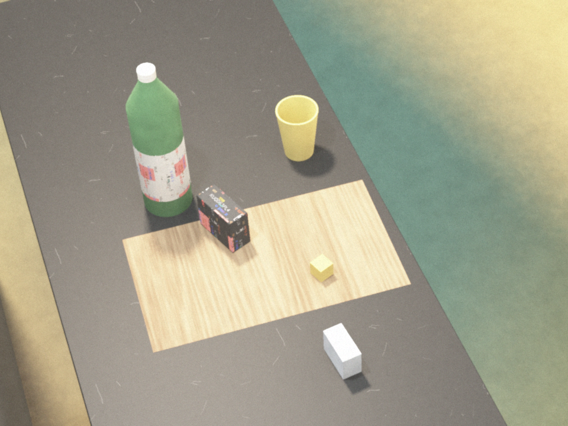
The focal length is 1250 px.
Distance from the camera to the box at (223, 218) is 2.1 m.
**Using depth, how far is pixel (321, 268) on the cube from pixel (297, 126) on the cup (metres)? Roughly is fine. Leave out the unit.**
0.3

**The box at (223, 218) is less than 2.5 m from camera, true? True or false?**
true

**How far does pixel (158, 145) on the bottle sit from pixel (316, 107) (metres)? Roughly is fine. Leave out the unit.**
0.3

